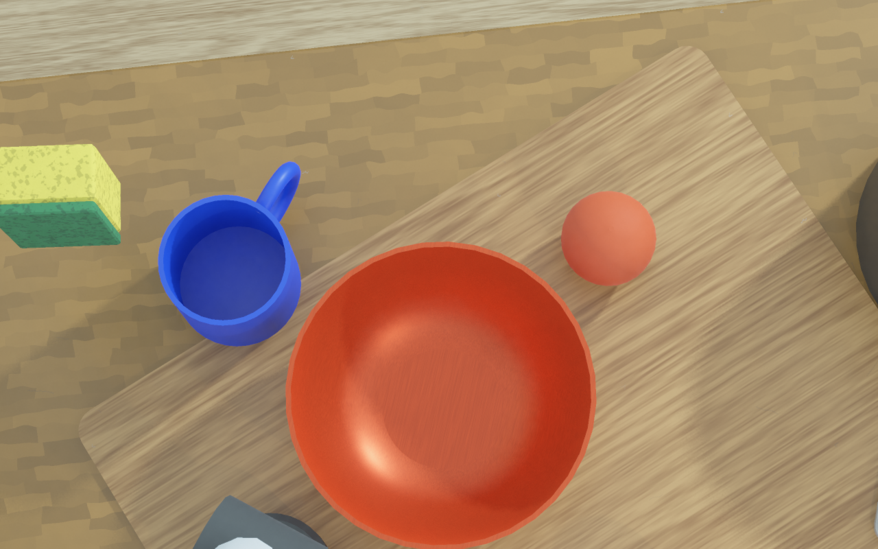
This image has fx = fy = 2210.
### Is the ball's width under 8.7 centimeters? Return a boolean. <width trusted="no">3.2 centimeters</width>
True

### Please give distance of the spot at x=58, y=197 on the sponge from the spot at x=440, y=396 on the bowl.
About 29.6 centimeters

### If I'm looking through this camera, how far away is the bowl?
About 132.8 centimeters

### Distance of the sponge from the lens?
About 113.9 centimeters

